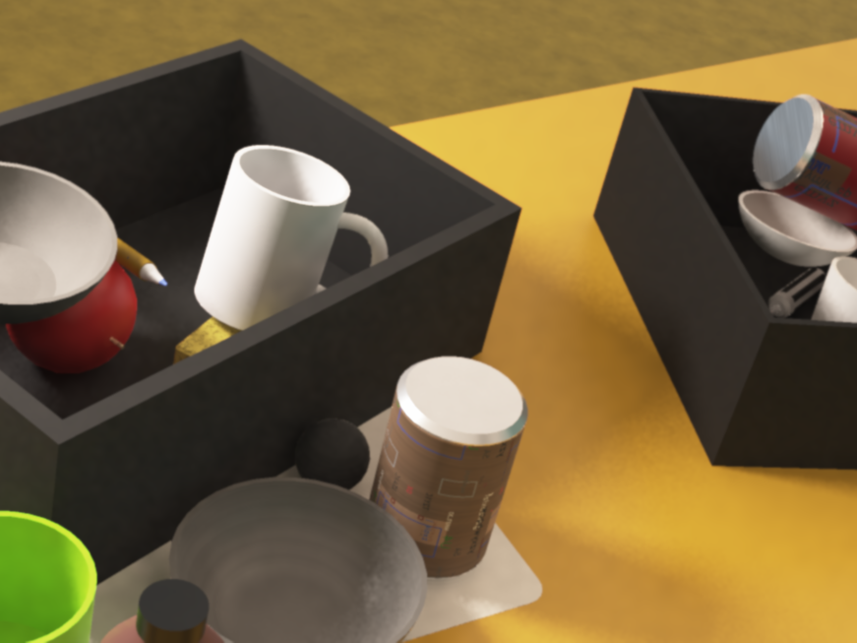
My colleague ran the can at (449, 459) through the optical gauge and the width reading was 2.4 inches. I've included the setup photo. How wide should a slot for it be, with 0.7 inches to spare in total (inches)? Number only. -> 3.1
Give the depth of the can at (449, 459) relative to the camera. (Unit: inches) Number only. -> 28.3
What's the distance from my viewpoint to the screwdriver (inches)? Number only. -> 40.5
